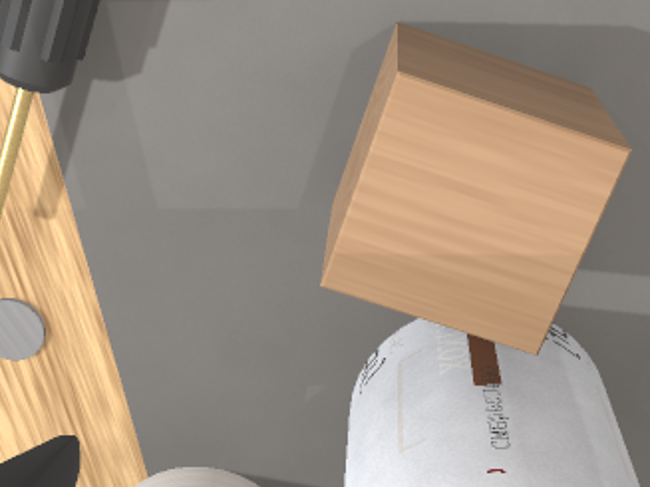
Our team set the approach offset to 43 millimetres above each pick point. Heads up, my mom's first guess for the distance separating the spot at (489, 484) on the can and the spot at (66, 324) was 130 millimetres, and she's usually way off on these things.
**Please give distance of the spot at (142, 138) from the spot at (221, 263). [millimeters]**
42 millimetres

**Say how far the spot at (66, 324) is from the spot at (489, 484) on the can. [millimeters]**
144 millimetres

